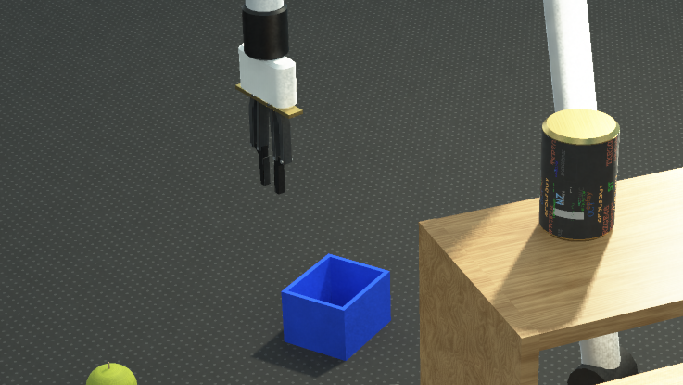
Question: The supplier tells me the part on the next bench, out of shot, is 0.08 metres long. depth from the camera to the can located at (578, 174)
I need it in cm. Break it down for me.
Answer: True size ≈ 12.7 cm
Opposite edges: (577, 241), (581, 109)
Size in pixels = √((581 - 577)² + (241 - 109)²) = 132 px
Focal length ≈ 1710 px
Distance from the camera = focal length · true size / size in pixels = 1710 · 12.7 / 132 = 164.5 cm
